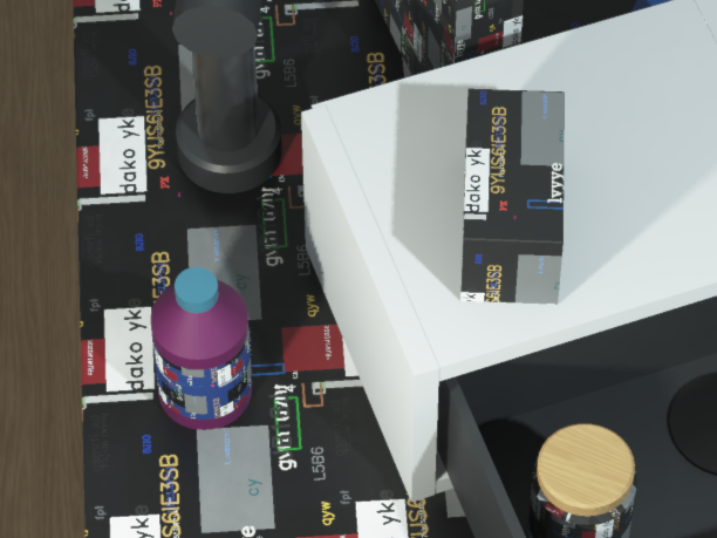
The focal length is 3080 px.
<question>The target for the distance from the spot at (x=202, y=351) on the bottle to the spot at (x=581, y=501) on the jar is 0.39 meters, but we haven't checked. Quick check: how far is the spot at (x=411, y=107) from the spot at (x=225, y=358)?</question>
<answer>0.22 meters</answer>
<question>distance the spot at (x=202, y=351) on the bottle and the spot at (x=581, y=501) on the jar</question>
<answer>0.29 meters</answer>
